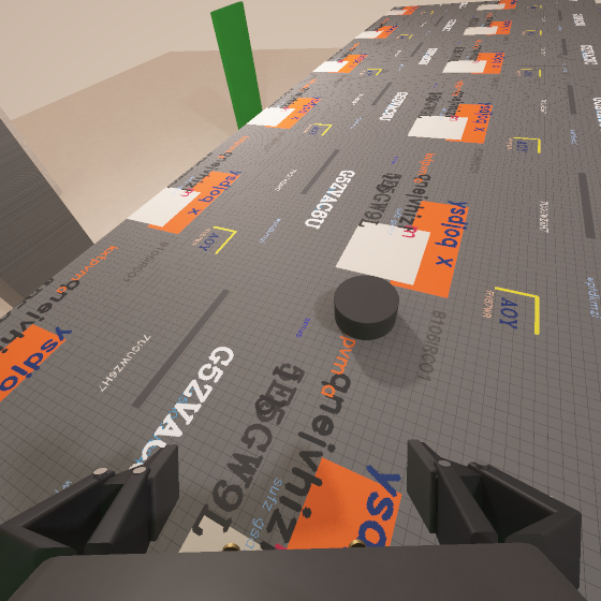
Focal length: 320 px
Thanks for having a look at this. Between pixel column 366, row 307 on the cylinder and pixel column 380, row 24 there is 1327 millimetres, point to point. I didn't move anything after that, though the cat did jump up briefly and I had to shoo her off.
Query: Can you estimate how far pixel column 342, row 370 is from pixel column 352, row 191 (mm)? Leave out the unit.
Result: 282
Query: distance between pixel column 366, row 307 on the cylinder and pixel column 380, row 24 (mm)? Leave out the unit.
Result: 1327
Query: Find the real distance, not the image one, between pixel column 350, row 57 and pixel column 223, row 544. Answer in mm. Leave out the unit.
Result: 1107
